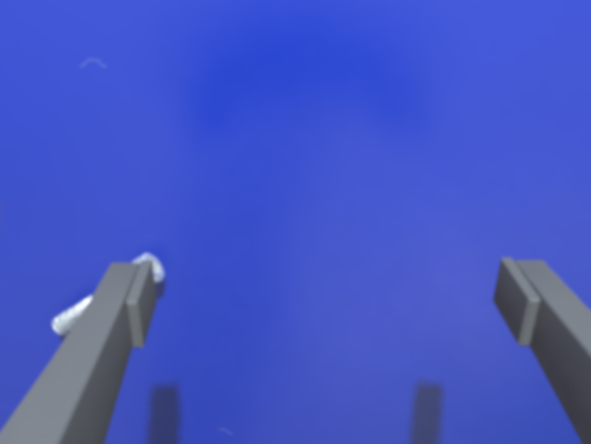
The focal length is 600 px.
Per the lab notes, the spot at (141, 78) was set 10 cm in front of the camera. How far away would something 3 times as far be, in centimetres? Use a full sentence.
Going by the figure you gave, it's 30 cm.

